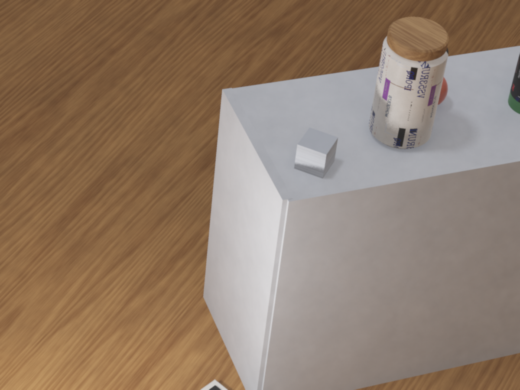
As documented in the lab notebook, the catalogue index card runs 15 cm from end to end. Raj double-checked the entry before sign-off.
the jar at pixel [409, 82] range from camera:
158 cm
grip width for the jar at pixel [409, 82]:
7 cm
